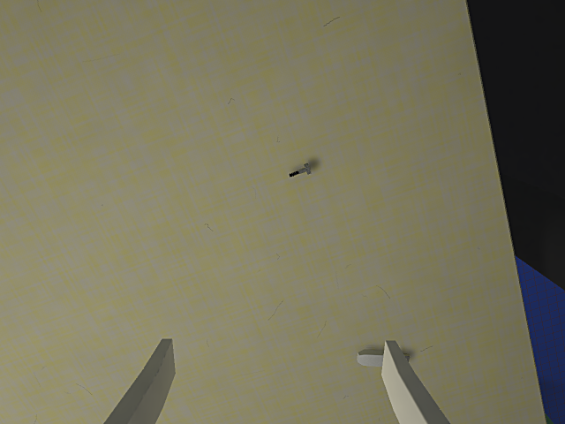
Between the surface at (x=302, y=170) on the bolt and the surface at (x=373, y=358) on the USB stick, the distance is 8 inches.
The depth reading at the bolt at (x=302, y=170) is 13 inches.
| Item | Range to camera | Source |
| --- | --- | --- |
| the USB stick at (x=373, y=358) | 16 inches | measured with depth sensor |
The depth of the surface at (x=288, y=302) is 16 inches.
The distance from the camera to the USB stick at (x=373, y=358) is 16 inches.
